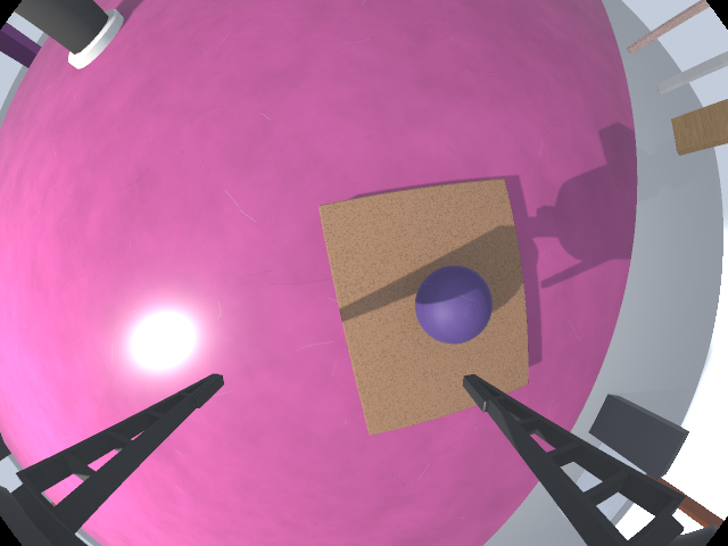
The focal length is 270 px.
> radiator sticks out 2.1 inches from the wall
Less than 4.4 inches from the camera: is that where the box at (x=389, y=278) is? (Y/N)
N
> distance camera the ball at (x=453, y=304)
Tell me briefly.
Approximately 4.5 inches.
